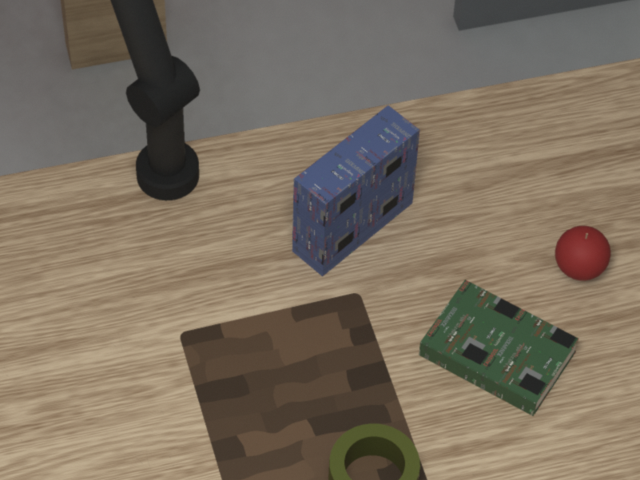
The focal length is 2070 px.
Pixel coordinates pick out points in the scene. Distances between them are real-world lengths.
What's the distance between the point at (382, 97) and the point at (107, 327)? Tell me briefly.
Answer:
About 1.51 meters, straight-line.
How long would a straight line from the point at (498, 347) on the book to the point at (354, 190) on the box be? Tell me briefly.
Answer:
Close to 0.28 meters.
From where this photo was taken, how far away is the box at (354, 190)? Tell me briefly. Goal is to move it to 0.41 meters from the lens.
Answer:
Somewhere near 2.72 meters.
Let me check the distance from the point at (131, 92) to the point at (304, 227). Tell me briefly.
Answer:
About 0.29 meters.
